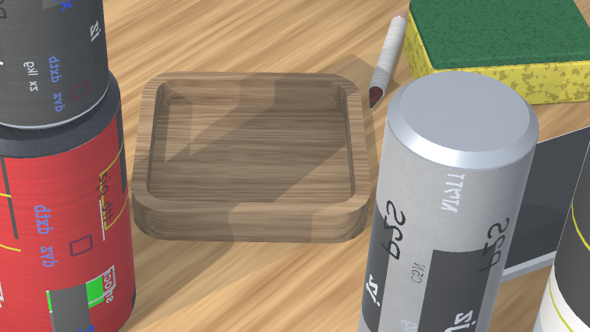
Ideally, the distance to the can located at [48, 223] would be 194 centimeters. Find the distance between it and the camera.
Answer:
40.9 centimeters
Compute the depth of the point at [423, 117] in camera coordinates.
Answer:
38.6 centimeters
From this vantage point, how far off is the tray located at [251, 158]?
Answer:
56.2 centimeters
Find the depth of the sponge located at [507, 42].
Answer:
59.2 centimeters
